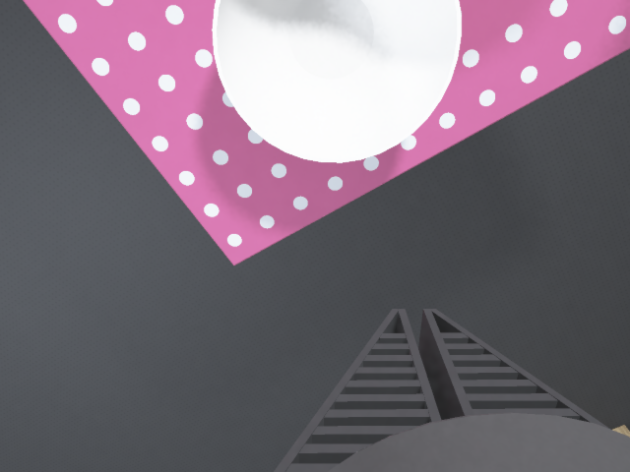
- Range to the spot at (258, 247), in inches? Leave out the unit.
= 21.2
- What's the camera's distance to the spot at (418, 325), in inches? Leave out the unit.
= 61.8
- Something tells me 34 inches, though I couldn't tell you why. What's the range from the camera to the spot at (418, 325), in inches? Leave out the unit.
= 61.8
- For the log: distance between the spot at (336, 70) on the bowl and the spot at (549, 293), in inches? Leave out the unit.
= 52.7
